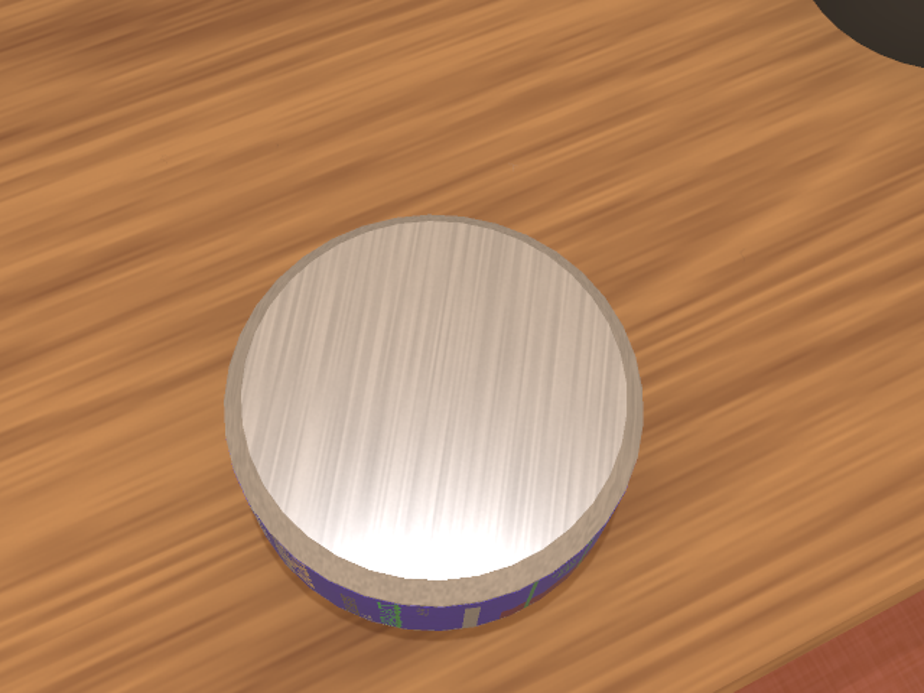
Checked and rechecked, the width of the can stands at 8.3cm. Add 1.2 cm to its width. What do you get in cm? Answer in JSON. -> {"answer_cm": 9.5}
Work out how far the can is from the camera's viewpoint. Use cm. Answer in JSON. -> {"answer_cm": 21.4}
